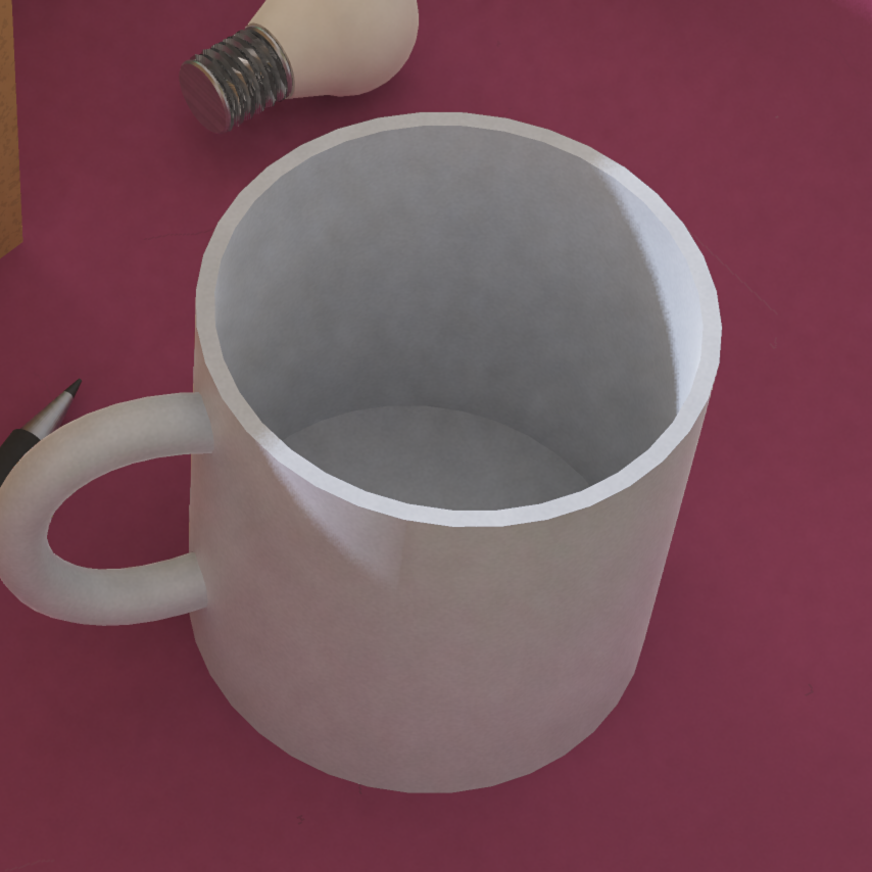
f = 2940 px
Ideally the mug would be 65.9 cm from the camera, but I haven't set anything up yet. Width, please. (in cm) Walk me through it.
Distance from the camera ≈ 48.3 cm
Opposite edges: (195, 312), (661, 576)
Size in pixels = √((661 - 195)² + (576 - 312)²) = 536 px
Physical size = distance from the camera × size in pixels / focal length = 48.3 × 536 / 2940 = 8.8 cm
